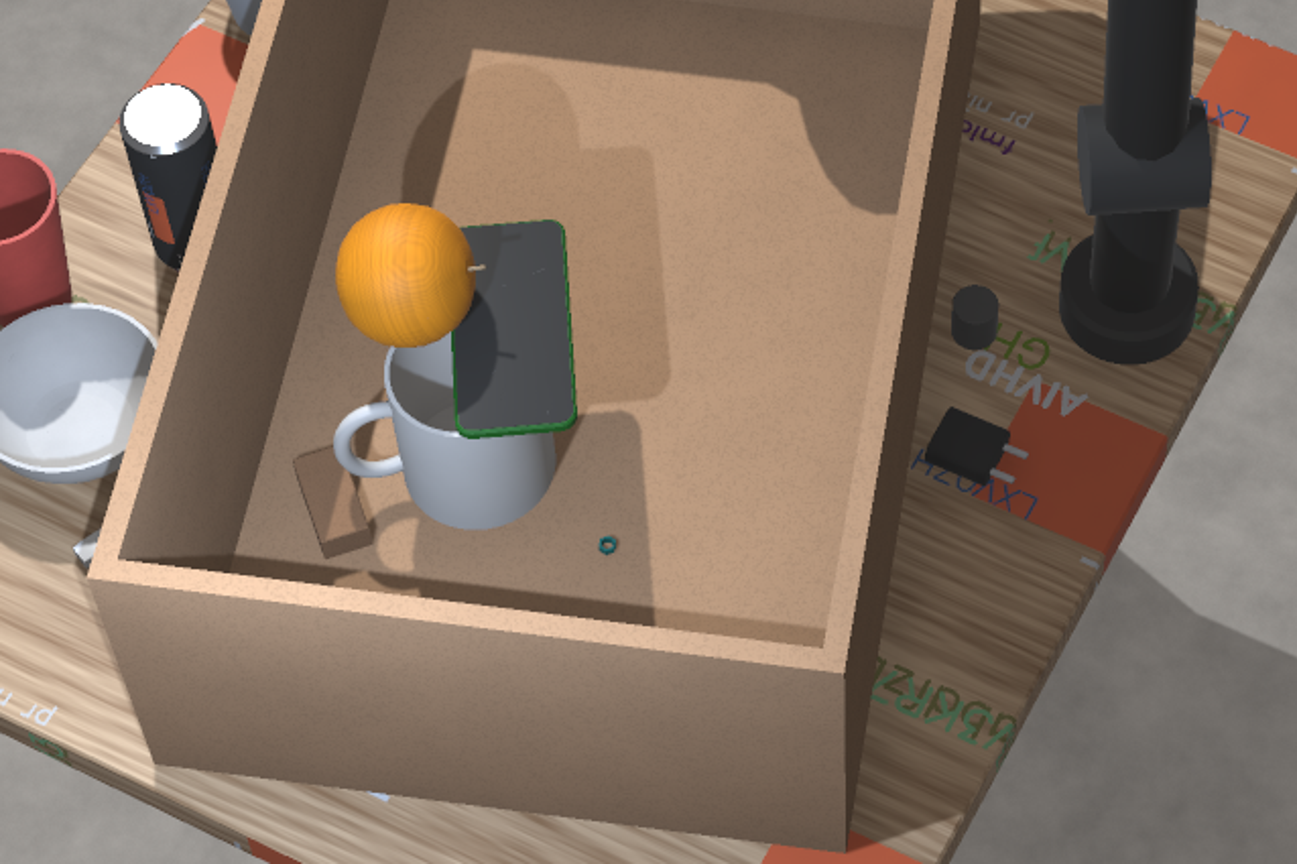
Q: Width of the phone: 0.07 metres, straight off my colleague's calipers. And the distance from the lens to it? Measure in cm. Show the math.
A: True span = 7.0 cm (from the question)
Edge pixels: (451, 333), (571, 325)
Span in pixels = √((571 - 451)² + (333 - 325)²) = 120 px
Focal length ≈ 3640 px
Distance from the camera = focal length · true span / span in pixels = 3640 · 7.0 / 120 = 212.3 cm
